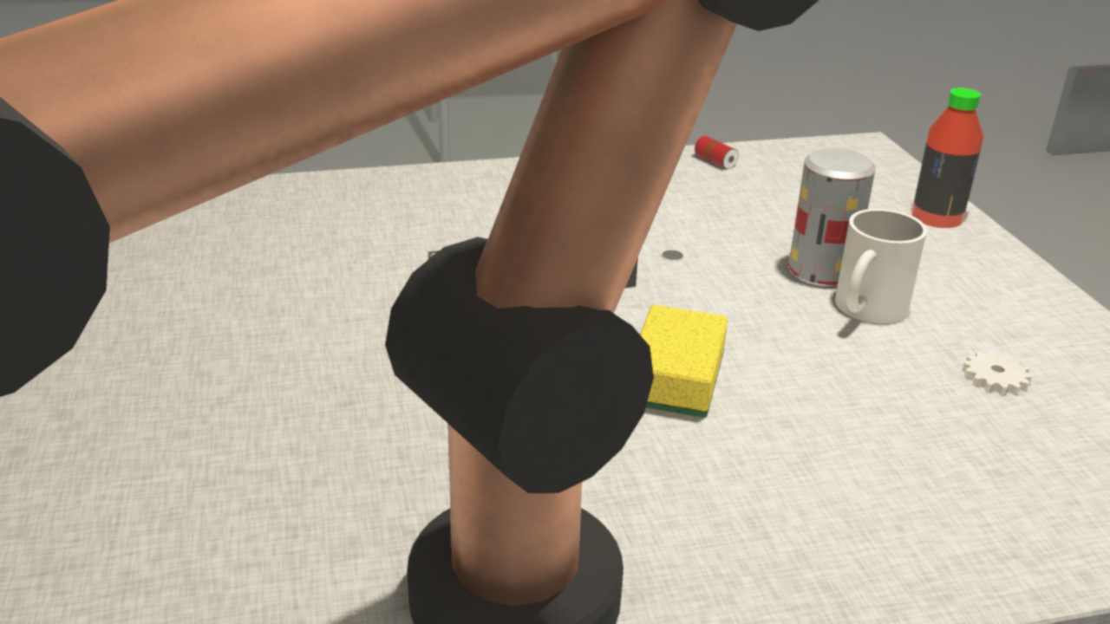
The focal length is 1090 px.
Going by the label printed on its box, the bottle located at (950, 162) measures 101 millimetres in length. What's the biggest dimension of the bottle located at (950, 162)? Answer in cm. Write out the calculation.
Real size = 10.1 cm (from the question)
Answer: 10.1 cm
